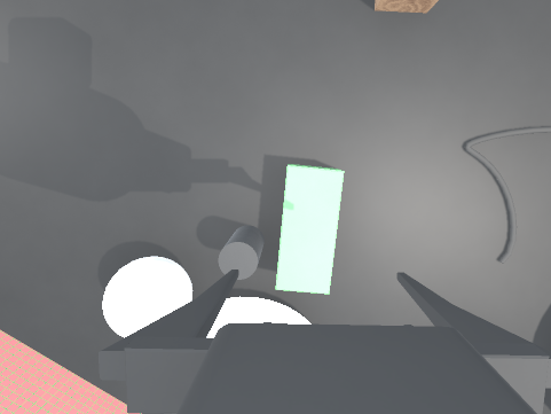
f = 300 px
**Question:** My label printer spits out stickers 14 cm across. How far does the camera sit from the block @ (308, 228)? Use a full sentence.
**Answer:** Relative to the camera, the block @ (308, 228) sits at a depth of 24.2 cm.

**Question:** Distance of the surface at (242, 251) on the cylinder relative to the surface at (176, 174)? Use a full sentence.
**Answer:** Measured point to point, the surface at (242, 251) on the cylinder and the surface at (176, 174) are 10.1 cm apart.

